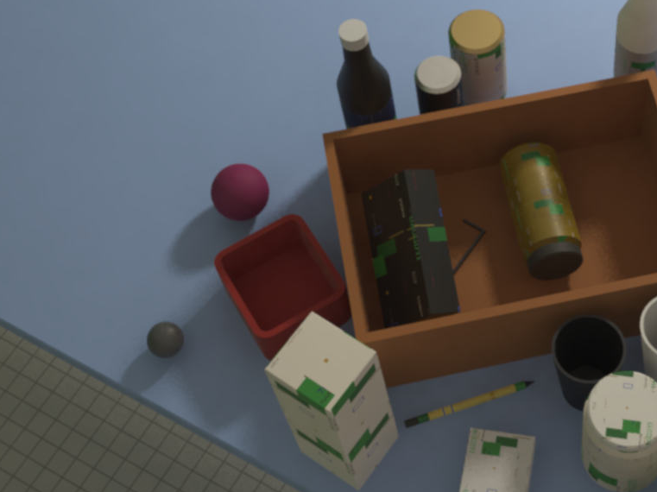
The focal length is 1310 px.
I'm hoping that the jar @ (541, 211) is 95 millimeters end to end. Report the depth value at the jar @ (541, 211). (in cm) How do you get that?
Physical span: about 15.9 cm
Edges: (522, 143), (559, 278)
Apparent span = sqrt((559 - 522)^2 + (278 - 143)^2) = 140 px
Distance = focal length * physical span / apparent span = 1310 * 15.9 / 140 = 148.8 cm
